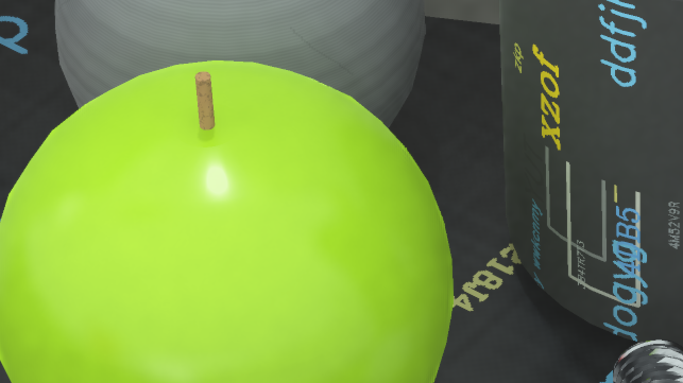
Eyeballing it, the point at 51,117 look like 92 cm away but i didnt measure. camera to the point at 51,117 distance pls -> 78.9 cm
